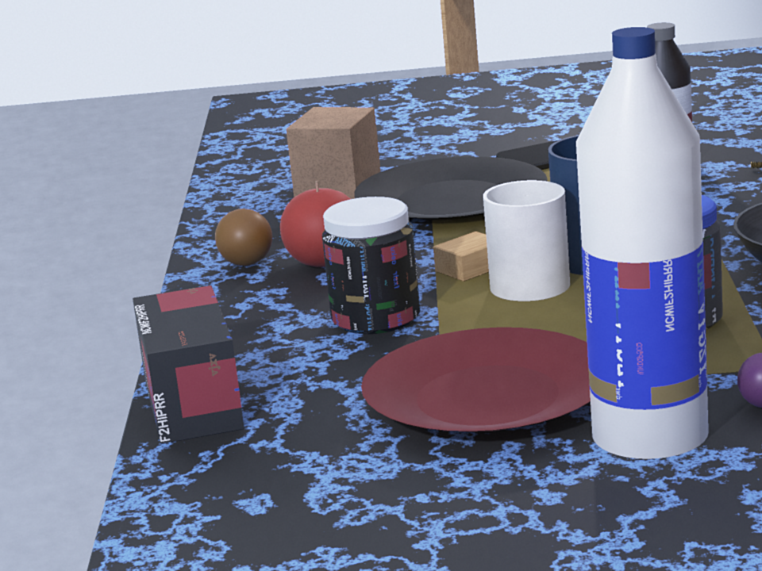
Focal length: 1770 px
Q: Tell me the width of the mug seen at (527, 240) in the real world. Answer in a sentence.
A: Width-wise, the mug seen at (527, 240) comes in at 0.07 m.
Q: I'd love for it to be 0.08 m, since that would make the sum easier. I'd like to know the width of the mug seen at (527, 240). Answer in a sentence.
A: Edge to edge, the mug seen at (527, 240) spans 0.07 m.
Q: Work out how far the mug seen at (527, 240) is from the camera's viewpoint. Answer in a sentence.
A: The z-distance from the camera to the mug seen at (527, 240) is 1.6 m.
